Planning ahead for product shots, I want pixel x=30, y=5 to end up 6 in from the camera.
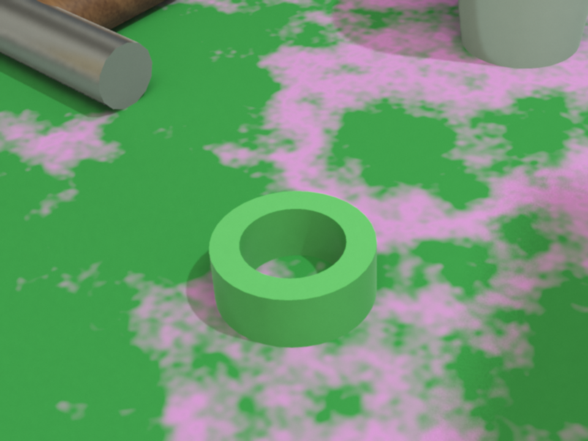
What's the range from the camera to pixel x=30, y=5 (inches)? 16.9 in.
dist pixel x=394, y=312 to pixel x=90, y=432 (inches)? roughly 3.8 in
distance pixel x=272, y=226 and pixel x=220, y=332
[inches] The distance is about 1.5 in.
